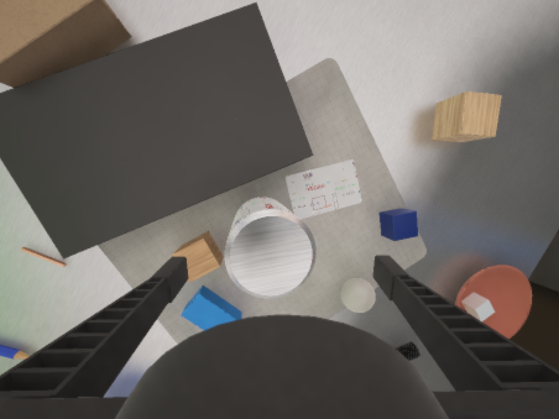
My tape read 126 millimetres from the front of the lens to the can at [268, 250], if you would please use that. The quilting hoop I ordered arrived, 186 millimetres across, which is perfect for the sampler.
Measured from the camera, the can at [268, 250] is 126 millimetres away.
